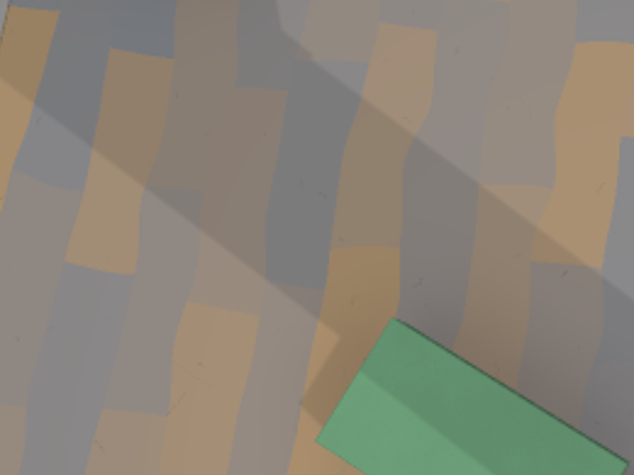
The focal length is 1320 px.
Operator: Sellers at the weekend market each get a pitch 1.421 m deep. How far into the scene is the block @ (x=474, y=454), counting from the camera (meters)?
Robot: 0.445 m
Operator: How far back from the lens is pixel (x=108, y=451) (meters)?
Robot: 0.509 m
